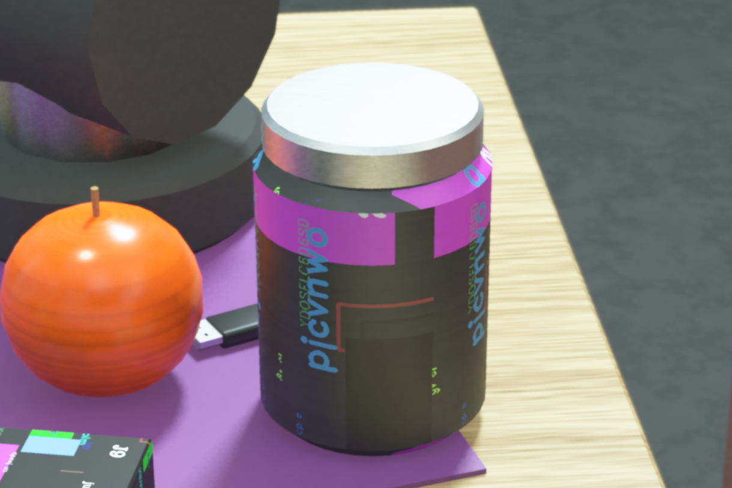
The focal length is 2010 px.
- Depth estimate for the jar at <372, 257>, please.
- 61.5 cm
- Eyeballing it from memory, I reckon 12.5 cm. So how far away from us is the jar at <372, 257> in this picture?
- 61.5 cm
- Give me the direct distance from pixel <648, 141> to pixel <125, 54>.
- 222.3 cm
